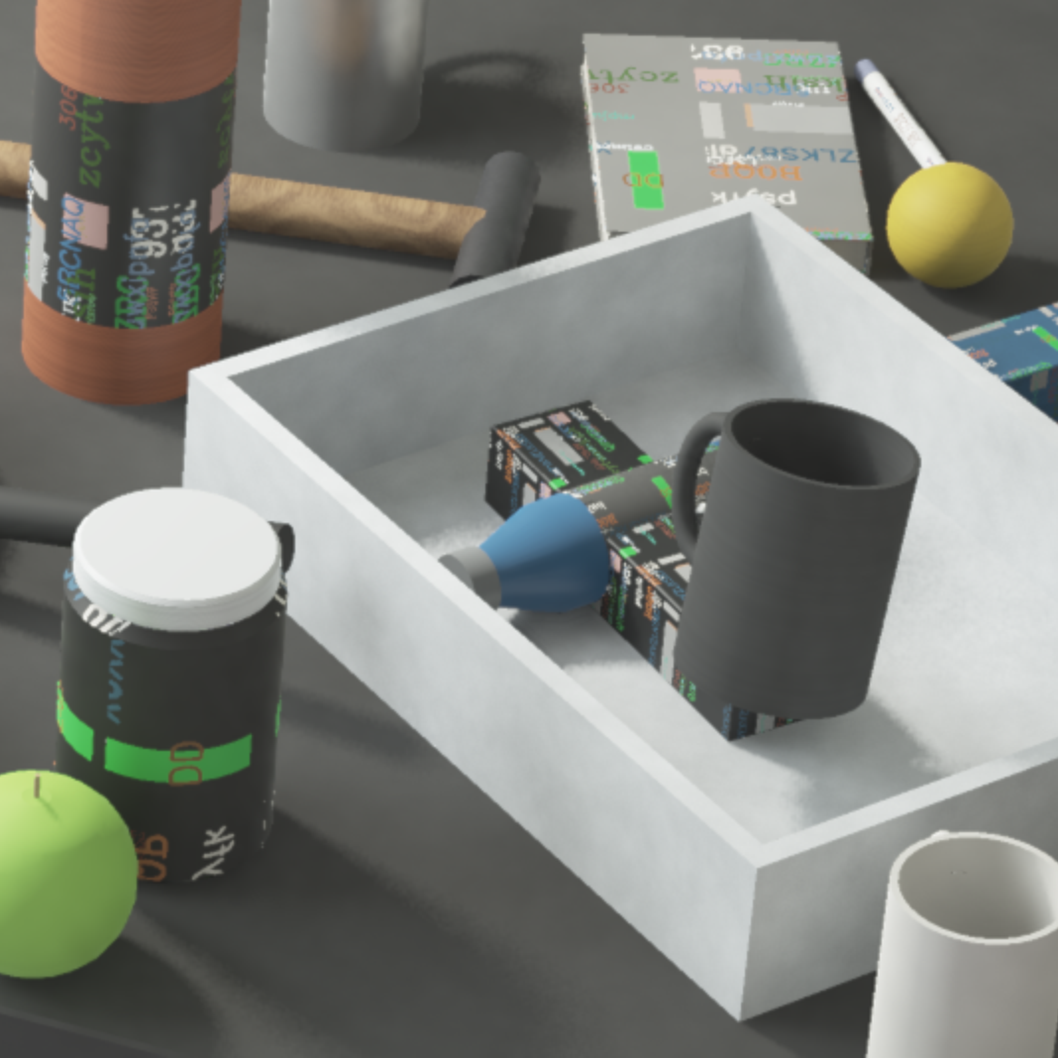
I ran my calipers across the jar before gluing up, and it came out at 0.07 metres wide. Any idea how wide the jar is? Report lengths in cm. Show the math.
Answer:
Real span ≈ 7.0 cm (your figure)
So the width is 7.0 cm.
